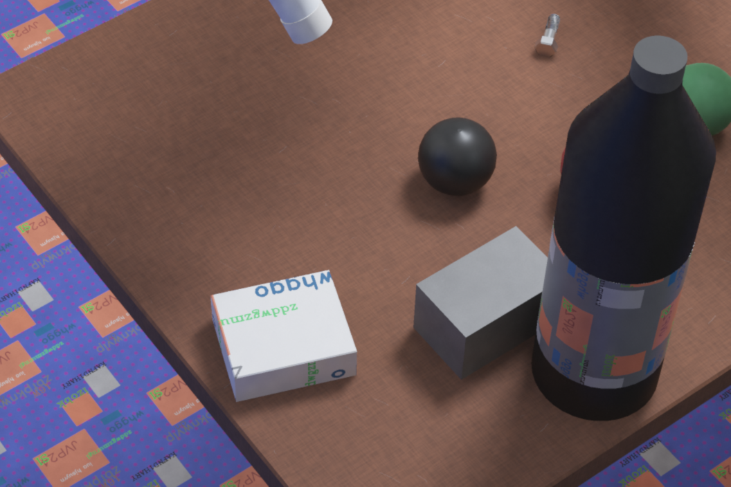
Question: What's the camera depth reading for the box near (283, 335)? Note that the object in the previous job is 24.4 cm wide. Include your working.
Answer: Actual span ≈ 8.8 cm
Opposite edges: (221, 349), (346, 321)
Span in the image = √((346 - 221)² + (349 - 321)²) = 128 px
Focal length ≈ 1820 px
Distance from the camera = focal length · actual span / span in the image = 1820 · 8.8 / 128 = 125.1 cm
